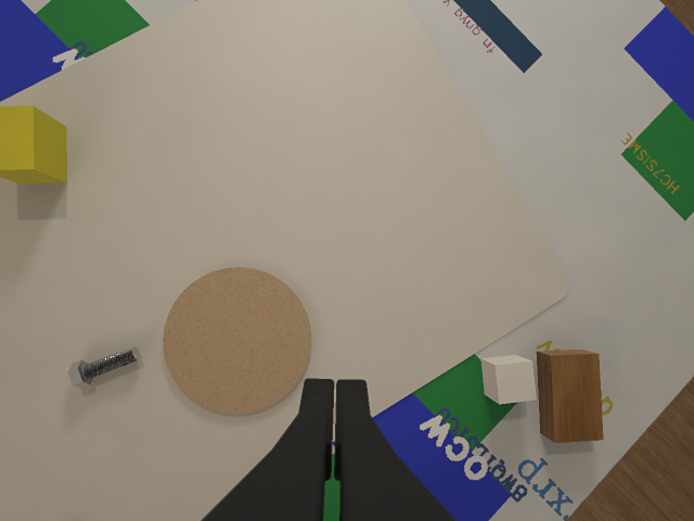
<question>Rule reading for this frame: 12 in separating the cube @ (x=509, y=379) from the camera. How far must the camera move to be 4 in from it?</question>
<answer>It works out to 8 in.</answer>
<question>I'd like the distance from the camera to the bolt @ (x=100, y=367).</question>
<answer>12 in from the camera.</answer>
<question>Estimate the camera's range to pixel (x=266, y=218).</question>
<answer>Depth: 13 in.</answer>
